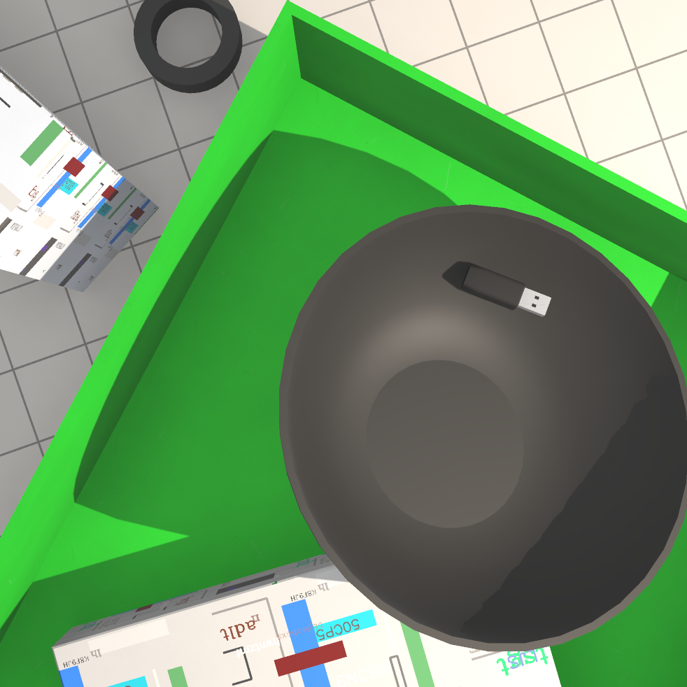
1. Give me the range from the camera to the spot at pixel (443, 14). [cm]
About 65 cm.
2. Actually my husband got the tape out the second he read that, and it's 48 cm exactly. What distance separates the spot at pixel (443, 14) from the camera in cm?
48 cm.
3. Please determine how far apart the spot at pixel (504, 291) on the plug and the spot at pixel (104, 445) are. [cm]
About 14.6 cm.
